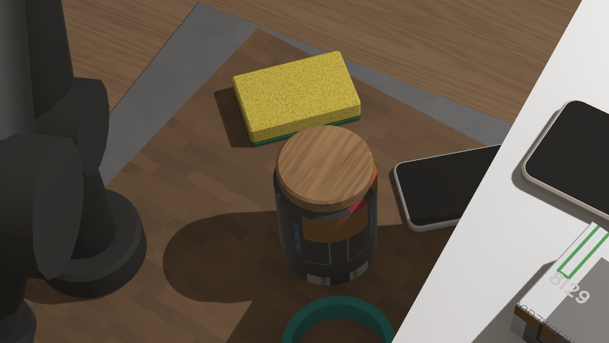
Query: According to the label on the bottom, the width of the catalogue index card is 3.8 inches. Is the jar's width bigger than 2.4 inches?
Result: Yes.
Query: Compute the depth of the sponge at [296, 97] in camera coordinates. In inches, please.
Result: 41.4 inches from the camera.
